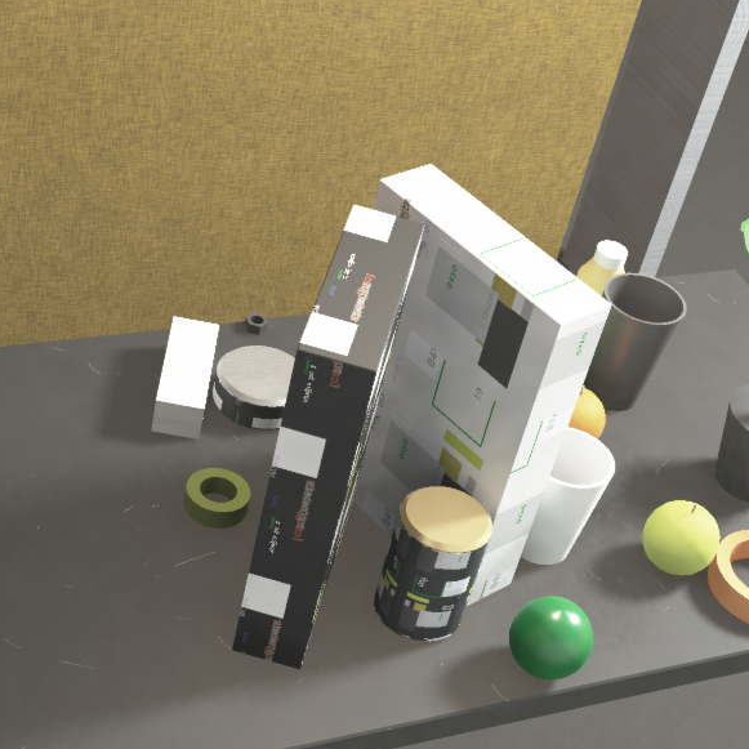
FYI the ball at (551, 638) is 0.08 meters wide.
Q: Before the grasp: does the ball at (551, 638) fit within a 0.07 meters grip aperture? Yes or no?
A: No
